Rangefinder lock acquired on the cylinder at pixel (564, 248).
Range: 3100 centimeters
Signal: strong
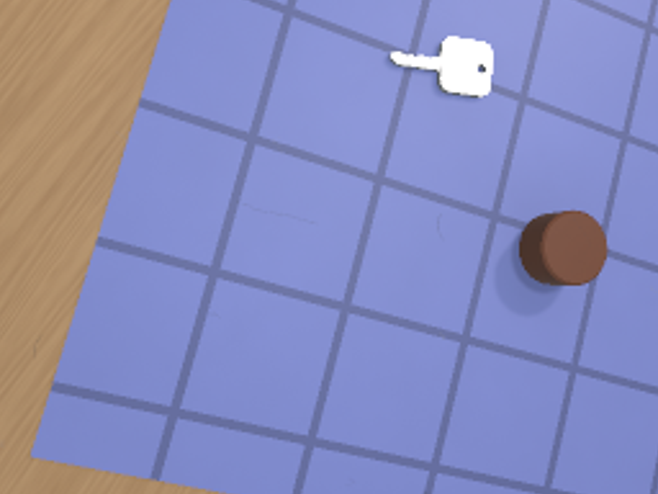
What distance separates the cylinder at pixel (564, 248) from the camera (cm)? Roughly 29.7 centimeters. The 3100 centimeters figure must have the wrong number or unit.
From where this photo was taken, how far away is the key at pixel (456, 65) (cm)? Its depth is about 30.6 centimeters.
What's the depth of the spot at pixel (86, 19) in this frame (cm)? Somewhere near 27.7 centimeters.
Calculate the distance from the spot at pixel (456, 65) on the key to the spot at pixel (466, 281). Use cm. It's about 8.8 centimeters.
